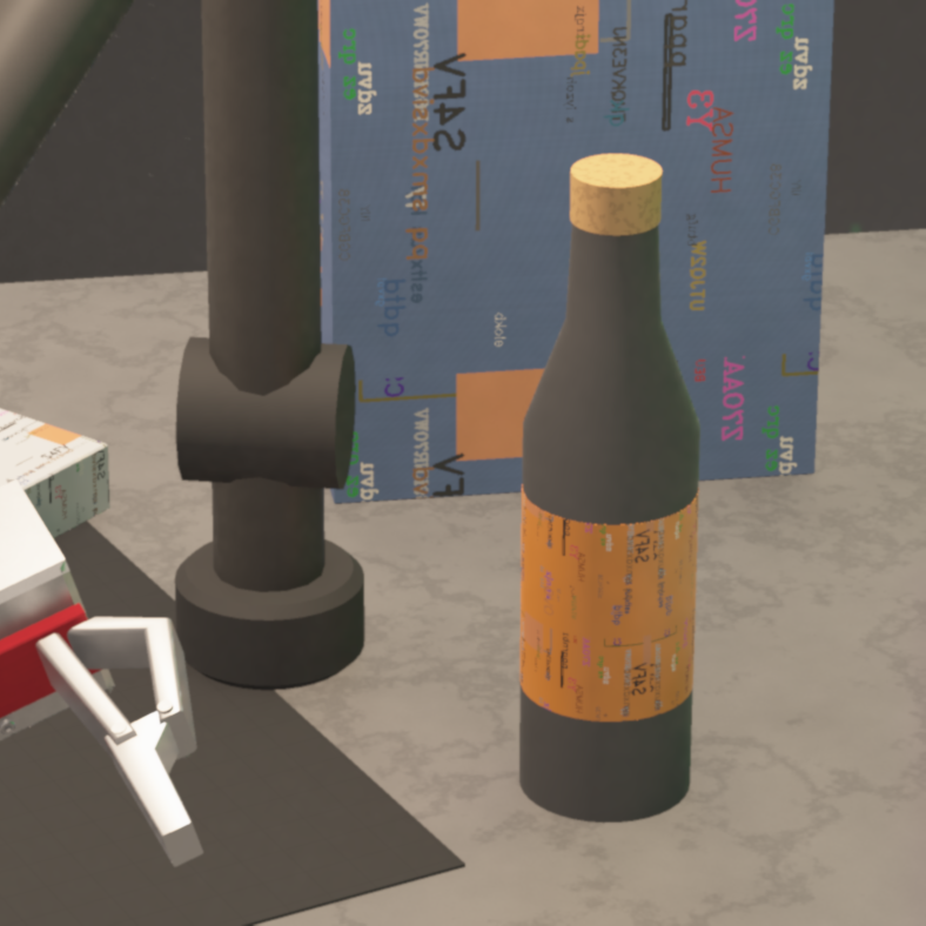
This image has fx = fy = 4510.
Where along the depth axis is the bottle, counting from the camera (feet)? 5 ft
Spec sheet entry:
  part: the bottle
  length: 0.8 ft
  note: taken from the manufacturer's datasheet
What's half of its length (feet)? 0.4 ft
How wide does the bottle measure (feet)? 0.2 ft
